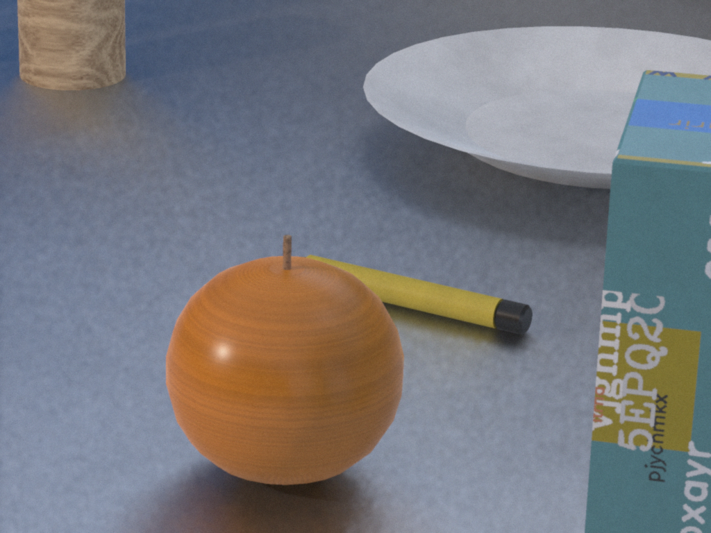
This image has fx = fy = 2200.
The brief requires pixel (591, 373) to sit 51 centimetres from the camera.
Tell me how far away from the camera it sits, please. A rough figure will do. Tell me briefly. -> It's about 74 centimetres away.
